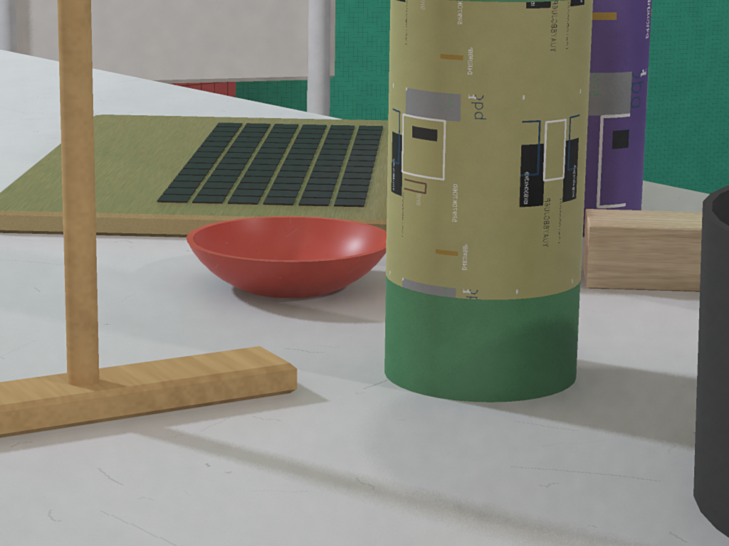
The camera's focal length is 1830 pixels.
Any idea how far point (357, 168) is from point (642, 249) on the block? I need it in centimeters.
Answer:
26.6 cm
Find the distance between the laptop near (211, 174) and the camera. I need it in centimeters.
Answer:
105.6 cm
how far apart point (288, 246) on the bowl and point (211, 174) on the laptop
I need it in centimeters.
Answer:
17.8 cm
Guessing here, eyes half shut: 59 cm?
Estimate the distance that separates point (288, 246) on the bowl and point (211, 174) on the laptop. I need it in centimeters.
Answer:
17.8 cm
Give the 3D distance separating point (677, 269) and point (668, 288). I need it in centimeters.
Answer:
1 cm
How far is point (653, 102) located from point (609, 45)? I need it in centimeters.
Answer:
345.4 cm
